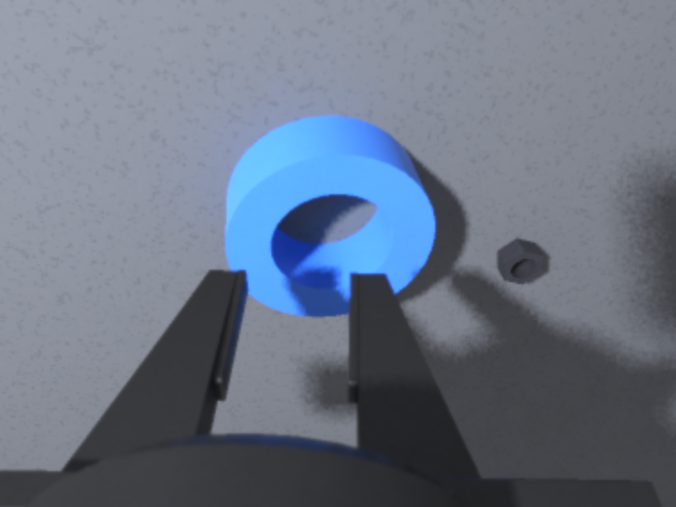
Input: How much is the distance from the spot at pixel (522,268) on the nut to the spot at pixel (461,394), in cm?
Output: 7 centimetres
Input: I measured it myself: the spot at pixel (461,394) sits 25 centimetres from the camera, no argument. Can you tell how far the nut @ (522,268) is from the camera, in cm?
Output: 20 centimetres
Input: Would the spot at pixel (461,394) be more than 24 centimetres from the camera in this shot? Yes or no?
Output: yes
